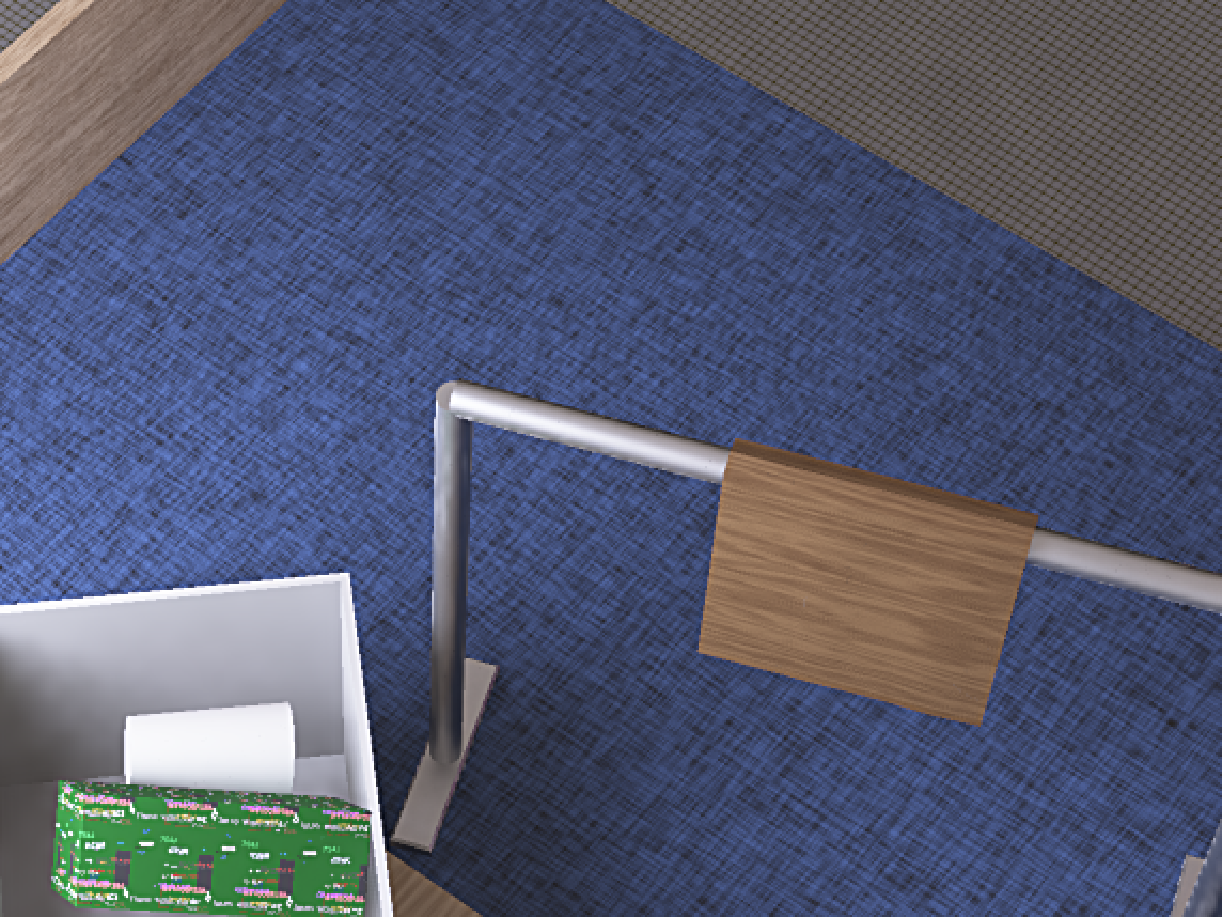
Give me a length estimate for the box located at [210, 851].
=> 19 cm.
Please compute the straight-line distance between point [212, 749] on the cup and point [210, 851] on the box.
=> 11 cm.
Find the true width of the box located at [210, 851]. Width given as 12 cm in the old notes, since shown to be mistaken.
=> 8 cm.
